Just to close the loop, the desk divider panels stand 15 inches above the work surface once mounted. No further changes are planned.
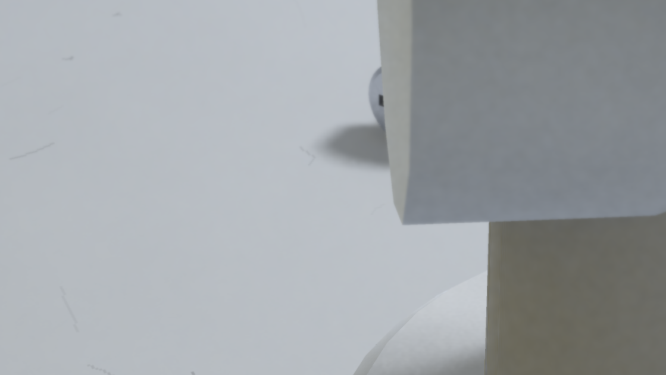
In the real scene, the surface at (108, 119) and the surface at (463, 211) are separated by 9 inches, point to point.
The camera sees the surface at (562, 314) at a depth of 9 inches.
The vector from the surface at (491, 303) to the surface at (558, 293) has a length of 1 inch.
